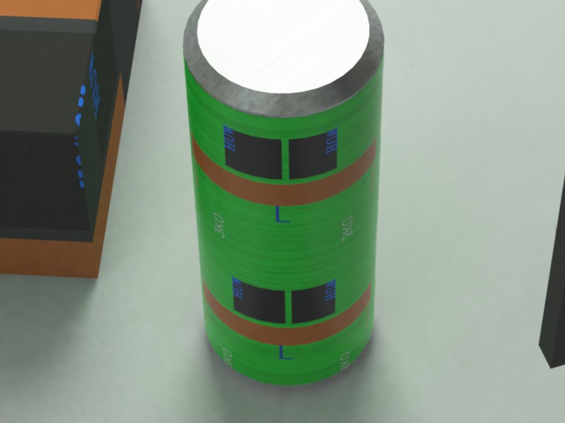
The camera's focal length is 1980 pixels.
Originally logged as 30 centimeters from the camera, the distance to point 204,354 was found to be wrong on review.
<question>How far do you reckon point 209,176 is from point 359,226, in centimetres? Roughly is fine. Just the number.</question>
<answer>5</answer>
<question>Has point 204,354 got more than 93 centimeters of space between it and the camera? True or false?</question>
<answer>False.</answer>
